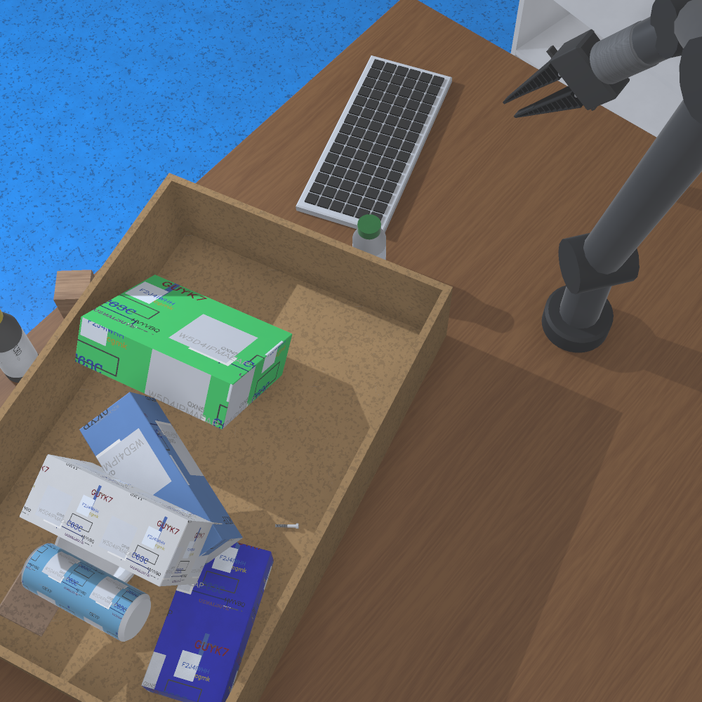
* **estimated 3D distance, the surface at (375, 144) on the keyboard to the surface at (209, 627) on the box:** 0.719 m
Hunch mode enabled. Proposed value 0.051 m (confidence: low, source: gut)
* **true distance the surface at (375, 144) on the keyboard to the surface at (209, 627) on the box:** 0.719 m
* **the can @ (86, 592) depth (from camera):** 1.032 m
